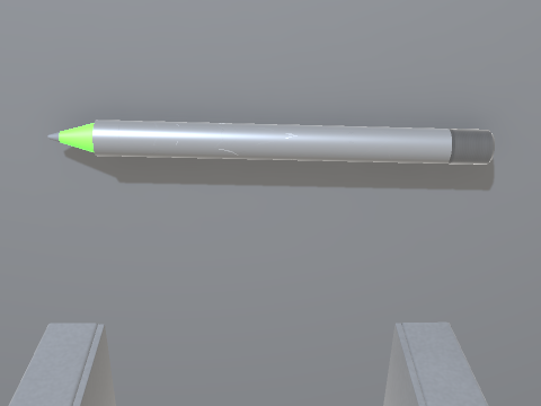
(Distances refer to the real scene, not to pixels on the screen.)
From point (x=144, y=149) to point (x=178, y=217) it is 34 millimeters.
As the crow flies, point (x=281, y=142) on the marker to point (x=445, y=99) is 57 millimeters.
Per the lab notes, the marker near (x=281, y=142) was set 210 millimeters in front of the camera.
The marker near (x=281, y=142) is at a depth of 210 millimeters.
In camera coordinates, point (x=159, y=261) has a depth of 244 millimeters.
